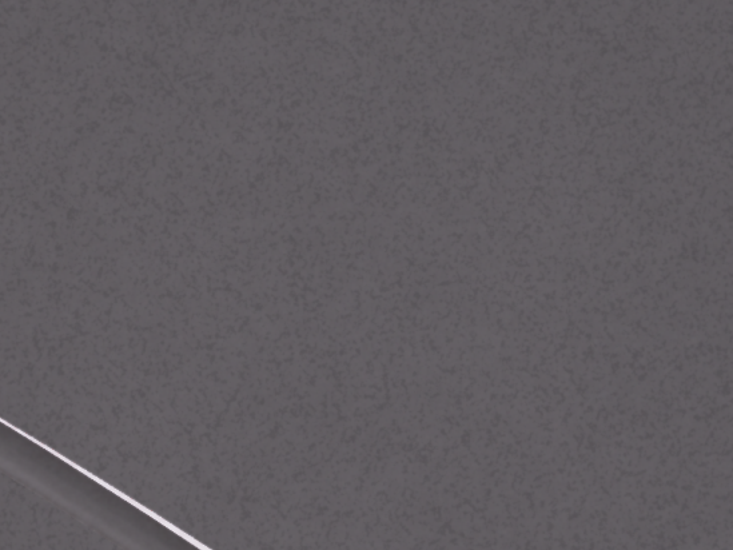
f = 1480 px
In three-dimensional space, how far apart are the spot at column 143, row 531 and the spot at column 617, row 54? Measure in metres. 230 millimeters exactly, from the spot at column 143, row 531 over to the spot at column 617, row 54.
0.23 metres.
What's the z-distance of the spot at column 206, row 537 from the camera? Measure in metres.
0.418 metres.
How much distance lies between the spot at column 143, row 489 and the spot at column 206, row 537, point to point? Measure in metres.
0.023 metres.
